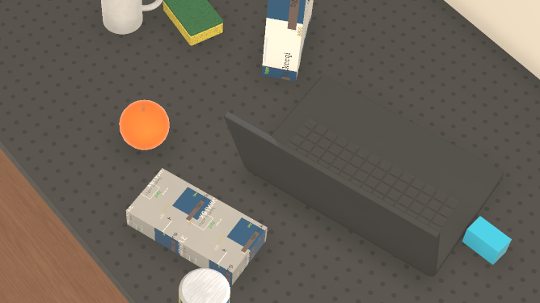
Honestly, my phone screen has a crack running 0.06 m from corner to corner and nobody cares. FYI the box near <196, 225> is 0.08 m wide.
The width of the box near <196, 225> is 0.08 m.
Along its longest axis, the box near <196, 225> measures 0.15 m.
